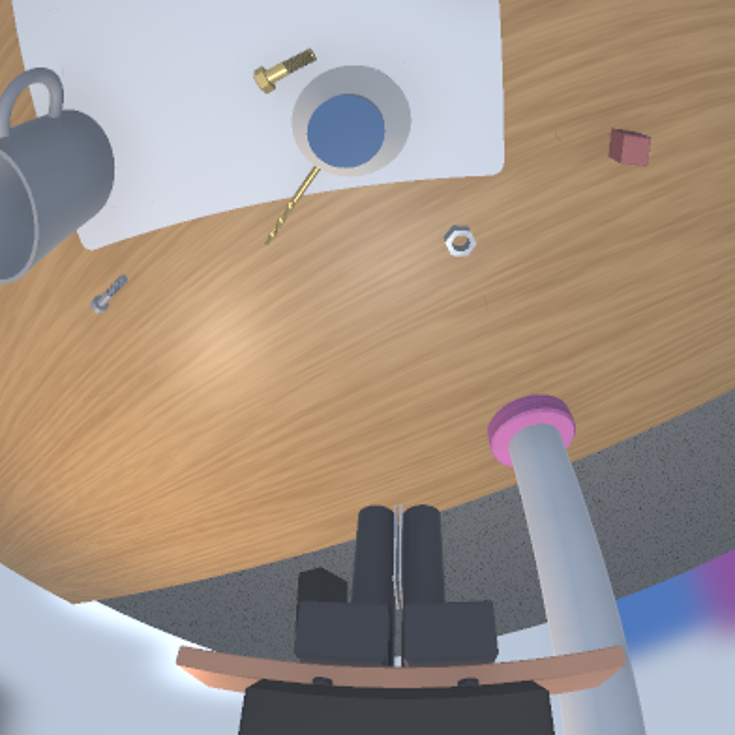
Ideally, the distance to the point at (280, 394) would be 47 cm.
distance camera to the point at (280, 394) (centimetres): 39
